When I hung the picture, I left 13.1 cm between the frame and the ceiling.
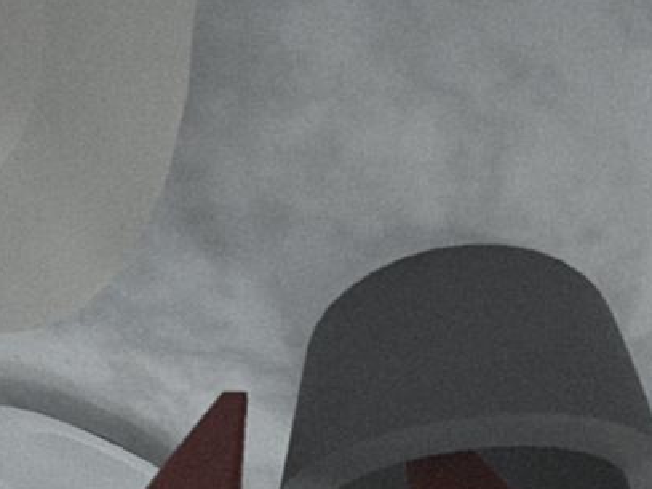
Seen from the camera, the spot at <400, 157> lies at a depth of 9.9 cm.
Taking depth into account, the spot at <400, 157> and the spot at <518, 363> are 4.8 cm apart.
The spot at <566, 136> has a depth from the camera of 9.1 cm.
